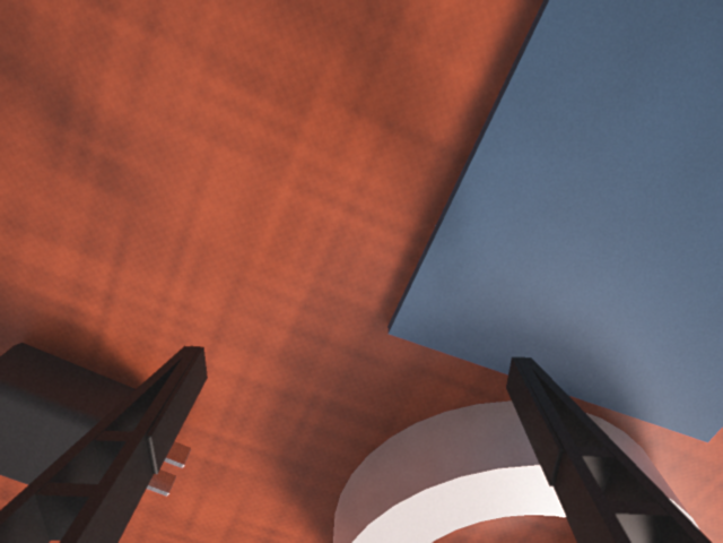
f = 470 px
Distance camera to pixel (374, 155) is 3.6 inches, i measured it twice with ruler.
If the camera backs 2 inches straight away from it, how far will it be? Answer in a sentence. That would be 5.6 inches.
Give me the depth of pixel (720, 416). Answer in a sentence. The depth of pixel (720, 416) is 4.5 inches.
